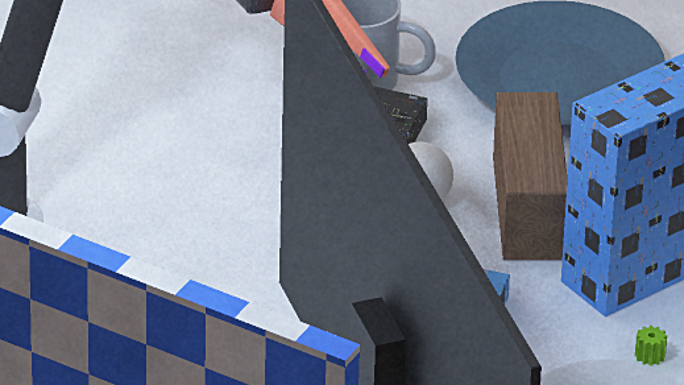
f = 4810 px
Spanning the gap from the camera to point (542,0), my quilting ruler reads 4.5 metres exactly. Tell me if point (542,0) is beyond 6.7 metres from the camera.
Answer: no
